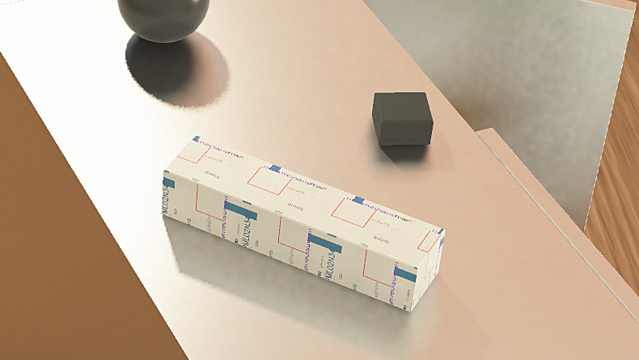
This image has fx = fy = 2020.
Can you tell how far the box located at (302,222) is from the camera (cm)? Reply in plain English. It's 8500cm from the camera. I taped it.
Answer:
I think there's been a mix-up: it looks like 126cm, not 8500cm.
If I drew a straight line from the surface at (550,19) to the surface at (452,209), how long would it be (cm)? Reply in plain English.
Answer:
About 28cm apart.
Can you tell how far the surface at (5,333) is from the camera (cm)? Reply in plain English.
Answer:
Its depth is about 161cm.
